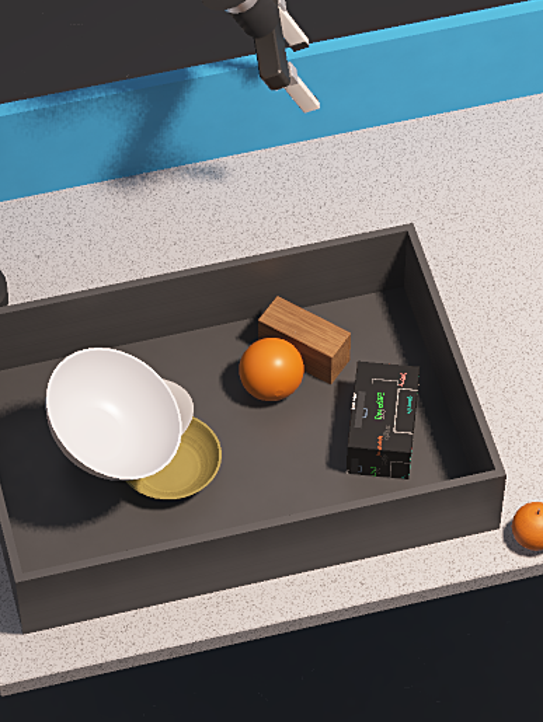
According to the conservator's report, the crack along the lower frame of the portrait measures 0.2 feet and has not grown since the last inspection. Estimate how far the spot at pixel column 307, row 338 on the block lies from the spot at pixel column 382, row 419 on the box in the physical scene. 0.5 feet
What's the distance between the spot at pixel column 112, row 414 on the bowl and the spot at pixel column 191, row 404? 0.3 feet
